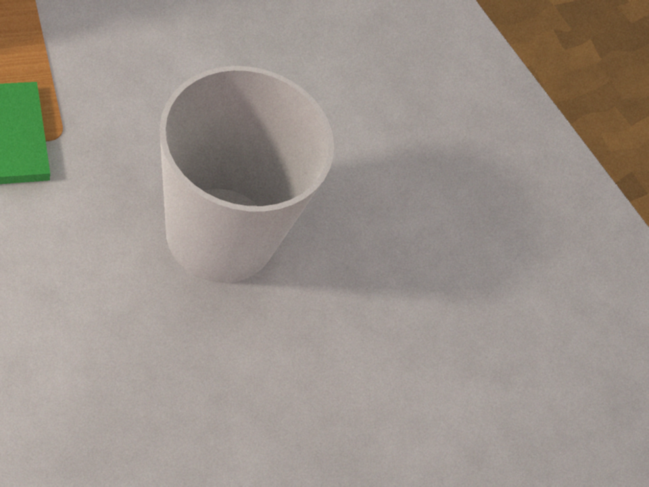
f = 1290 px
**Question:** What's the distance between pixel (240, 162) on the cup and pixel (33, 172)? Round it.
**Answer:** Straight line: 12 cm.

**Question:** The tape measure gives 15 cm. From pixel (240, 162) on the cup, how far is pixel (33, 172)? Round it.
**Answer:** It's 15 cm.

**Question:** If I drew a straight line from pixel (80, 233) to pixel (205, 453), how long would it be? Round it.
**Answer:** It comes to 19 cm.

